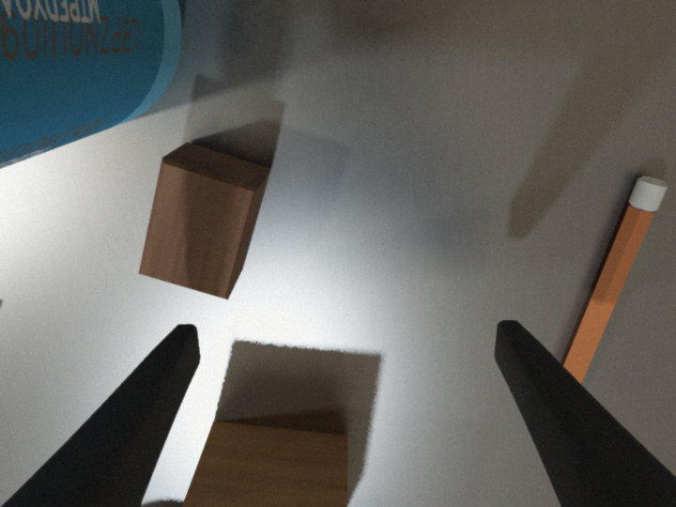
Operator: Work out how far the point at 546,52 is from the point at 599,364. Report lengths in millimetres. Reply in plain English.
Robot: It's about 102 mm.
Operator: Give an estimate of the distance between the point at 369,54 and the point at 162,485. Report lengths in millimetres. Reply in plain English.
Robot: Approximately 169 mm.
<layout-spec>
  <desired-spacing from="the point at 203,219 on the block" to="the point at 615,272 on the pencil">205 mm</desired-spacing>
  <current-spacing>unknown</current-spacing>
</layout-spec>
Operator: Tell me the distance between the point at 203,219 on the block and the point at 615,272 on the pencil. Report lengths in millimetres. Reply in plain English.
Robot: ~119 mm
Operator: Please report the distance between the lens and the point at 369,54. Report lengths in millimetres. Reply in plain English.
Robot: It's about 148 mm away.
